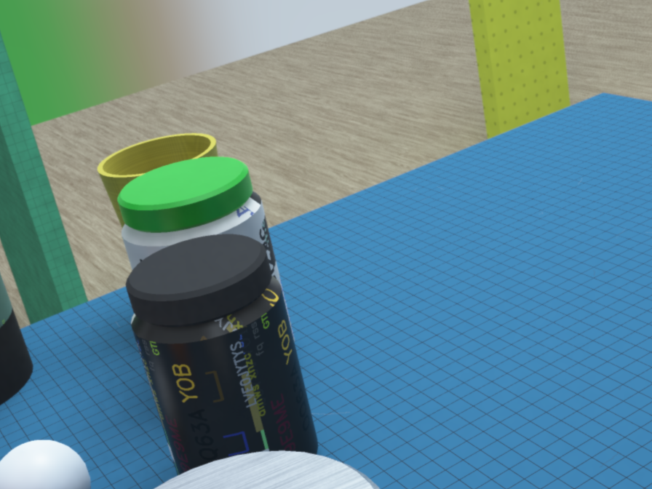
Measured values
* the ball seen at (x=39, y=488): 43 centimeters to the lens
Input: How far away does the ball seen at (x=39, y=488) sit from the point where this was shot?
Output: 43 centimeters
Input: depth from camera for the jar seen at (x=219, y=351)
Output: ~40.9 centimeters
